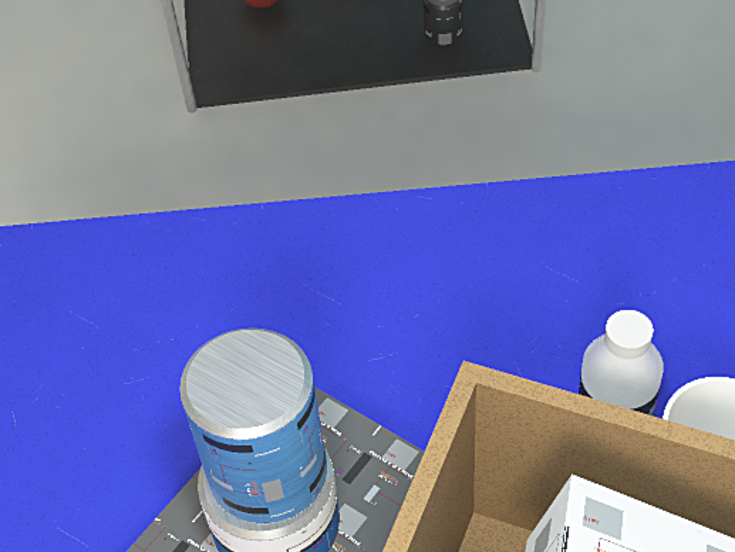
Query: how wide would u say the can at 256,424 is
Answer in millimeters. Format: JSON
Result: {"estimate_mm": 70}
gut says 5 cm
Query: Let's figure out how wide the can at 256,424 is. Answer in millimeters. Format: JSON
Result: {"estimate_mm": 70}
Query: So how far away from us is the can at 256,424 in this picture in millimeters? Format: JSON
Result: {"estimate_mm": 720}
